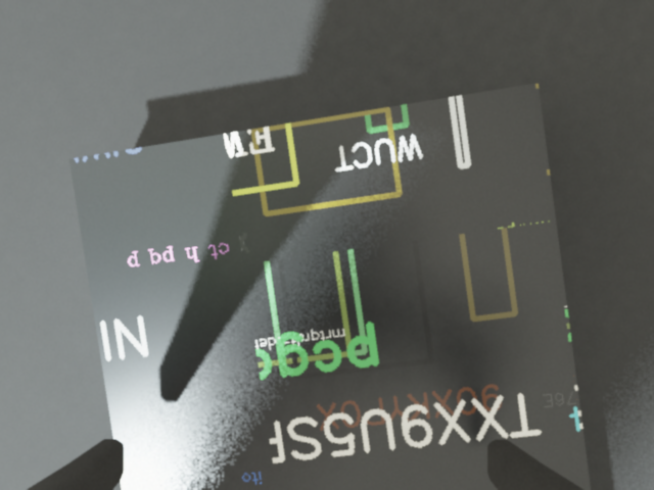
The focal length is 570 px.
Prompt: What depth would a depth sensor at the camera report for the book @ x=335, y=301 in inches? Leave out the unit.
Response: 5.7

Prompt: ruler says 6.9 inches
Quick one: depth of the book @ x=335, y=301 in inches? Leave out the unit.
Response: 6.9

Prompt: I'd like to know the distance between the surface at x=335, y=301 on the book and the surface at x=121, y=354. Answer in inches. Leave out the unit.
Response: 2.8

